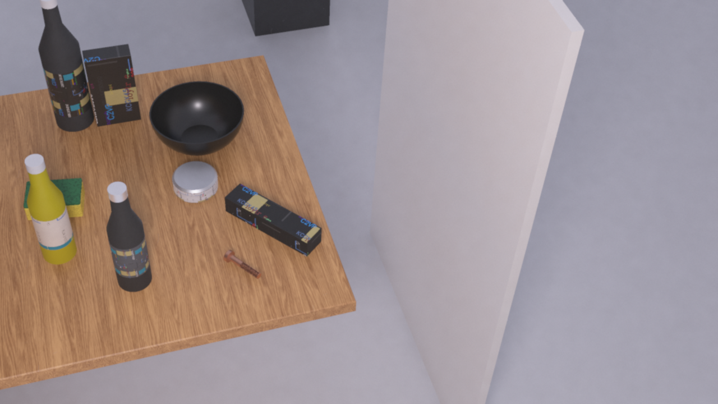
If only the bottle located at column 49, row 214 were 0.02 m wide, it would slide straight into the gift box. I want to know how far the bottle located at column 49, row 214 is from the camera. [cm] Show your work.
True size ≈ 5.8 cm
Endpoints: (30, 213), (65, 204)
Size in the image = √((65 - 30)² + (213 - 204)²) = 36 px
Focal length ≈ 970 px
Distance from the camera = focal length × true size / size in the image = 970 × 5.8 / 36 = 156.3 cm
